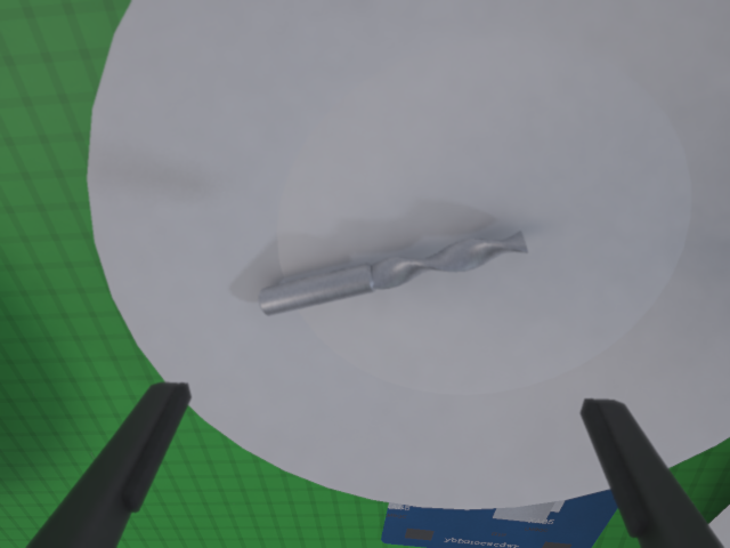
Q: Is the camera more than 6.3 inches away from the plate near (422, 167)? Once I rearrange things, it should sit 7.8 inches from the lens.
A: Nope
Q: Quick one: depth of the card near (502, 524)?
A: 7.9 inches
